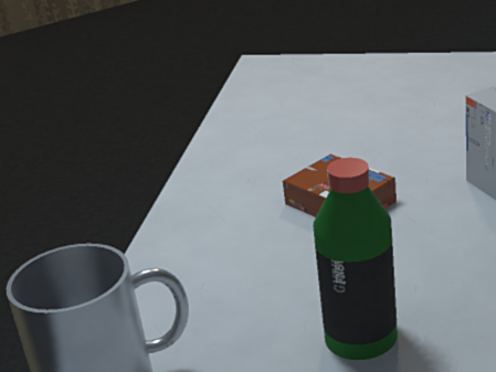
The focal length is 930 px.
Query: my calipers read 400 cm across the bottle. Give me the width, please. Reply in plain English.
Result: I think there's been a mix-up: it looks like 5.7 cm, not 400 cm.
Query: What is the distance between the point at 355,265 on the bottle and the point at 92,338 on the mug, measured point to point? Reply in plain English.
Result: I get 18.9 cm.
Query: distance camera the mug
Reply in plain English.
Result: About 63.5 cm from the camera.
